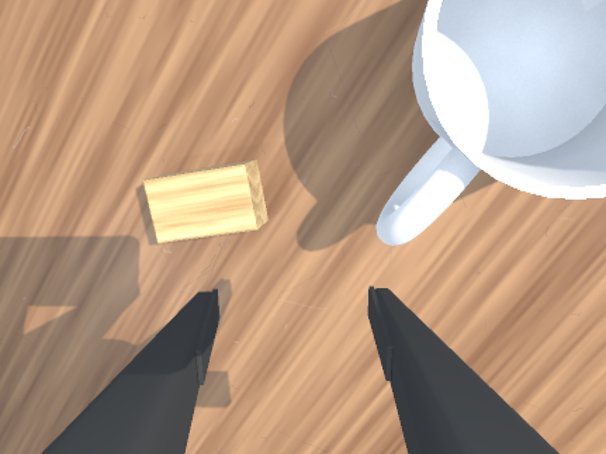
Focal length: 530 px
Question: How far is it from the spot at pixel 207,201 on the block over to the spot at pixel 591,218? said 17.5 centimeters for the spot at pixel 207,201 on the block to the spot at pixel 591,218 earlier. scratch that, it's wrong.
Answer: 14.9 centimeters

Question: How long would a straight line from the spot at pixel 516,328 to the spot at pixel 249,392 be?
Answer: 12.3 centimeters

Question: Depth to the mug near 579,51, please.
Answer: 19.1 centimeters

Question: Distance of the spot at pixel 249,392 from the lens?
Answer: 24.9 centimeters

